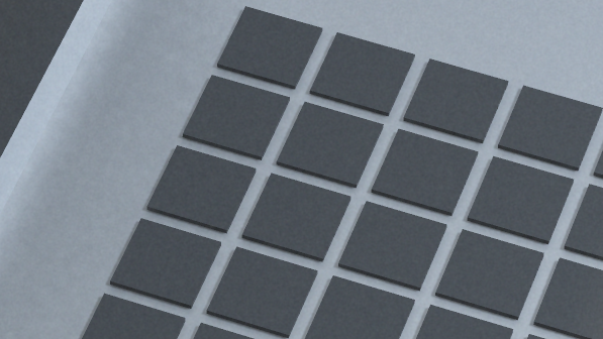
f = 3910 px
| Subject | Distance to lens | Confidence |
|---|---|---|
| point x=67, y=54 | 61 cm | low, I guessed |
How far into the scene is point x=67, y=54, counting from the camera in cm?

75.1 cm.

